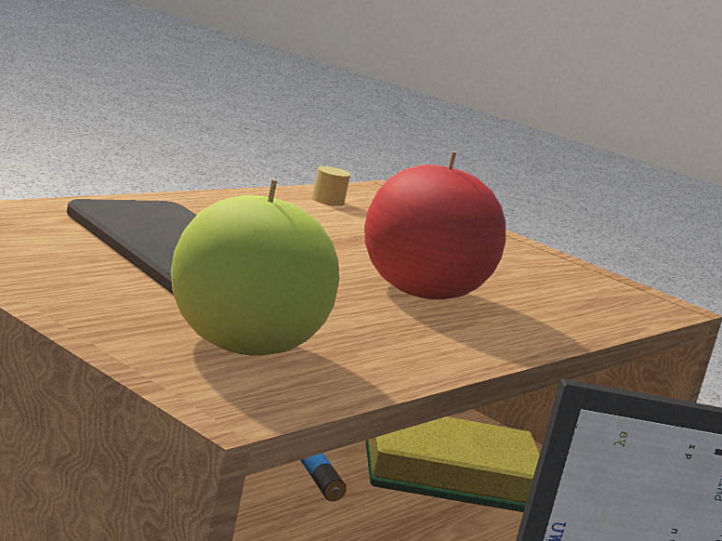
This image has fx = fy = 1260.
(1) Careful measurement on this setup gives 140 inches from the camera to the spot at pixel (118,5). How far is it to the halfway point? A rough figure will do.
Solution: That would be 70 inches.
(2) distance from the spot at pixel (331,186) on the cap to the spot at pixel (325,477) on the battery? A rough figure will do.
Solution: Straight line: 6 inches.
